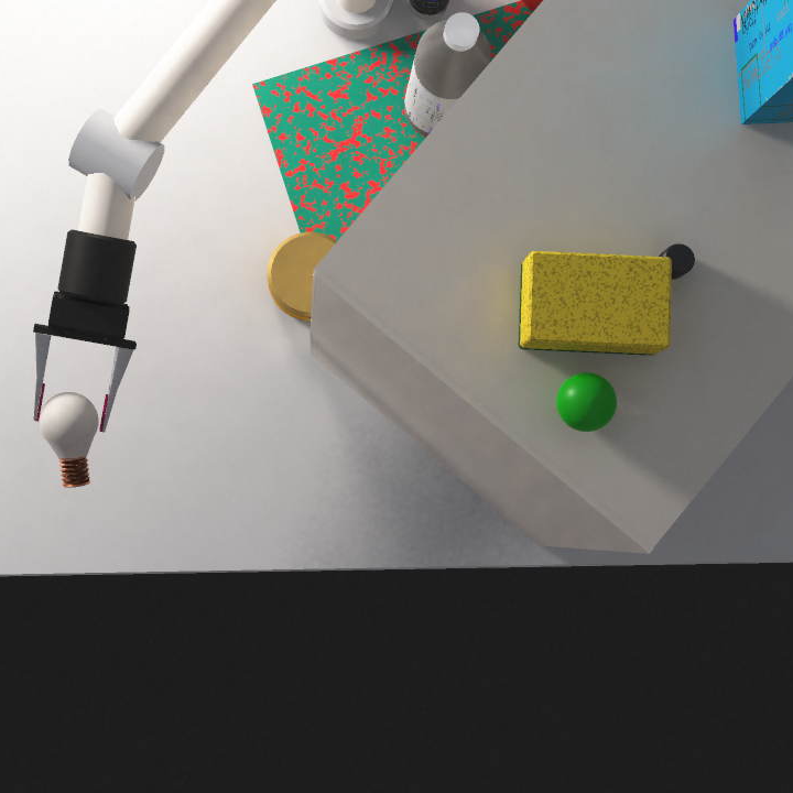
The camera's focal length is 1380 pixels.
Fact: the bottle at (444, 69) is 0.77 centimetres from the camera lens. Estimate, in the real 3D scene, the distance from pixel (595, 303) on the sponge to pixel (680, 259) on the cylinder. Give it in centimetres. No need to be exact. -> About 7 centimetres.
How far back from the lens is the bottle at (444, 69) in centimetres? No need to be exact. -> 0.77 centimetres can't be right. It looks like about 123 centimetres.
